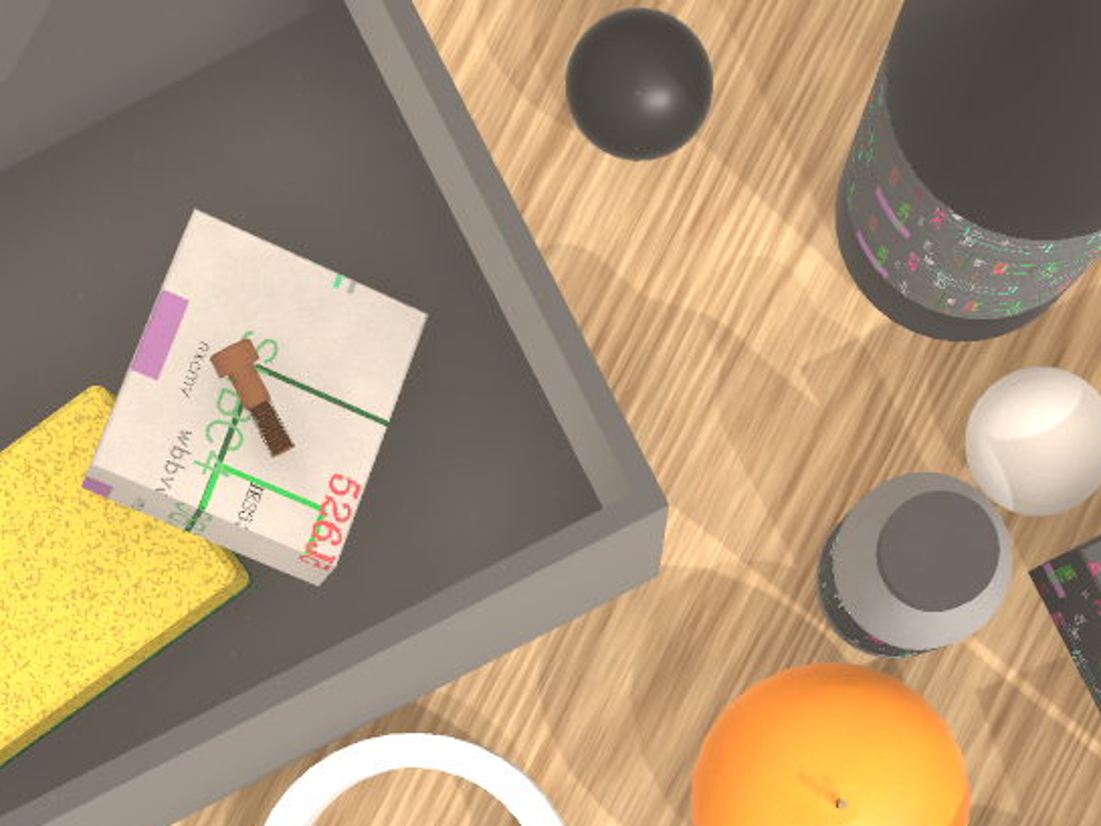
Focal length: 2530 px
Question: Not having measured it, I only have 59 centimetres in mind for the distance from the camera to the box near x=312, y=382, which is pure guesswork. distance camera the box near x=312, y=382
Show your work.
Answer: Actual span ~ 7.1 cm
Edge pixels: (138, 349), (378, 446)
Apparent span = sqrt((378 - 138)**2 + (446 - 349)**2) = 259 px
Depth = focal length * actual span / apparent span = 2530 * 7.1 / 259 = 69.4 cm
